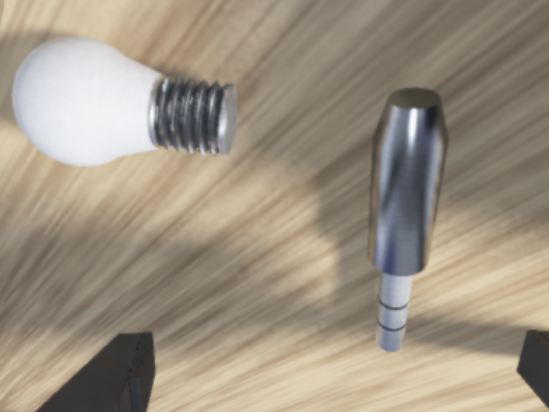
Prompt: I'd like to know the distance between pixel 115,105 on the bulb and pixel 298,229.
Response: 49 millimeters

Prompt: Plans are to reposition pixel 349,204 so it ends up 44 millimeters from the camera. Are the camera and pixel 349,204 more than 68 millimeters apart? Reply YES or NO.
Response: YES

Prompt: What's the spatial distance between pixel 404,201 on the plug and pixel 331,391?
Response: 87 millimeters

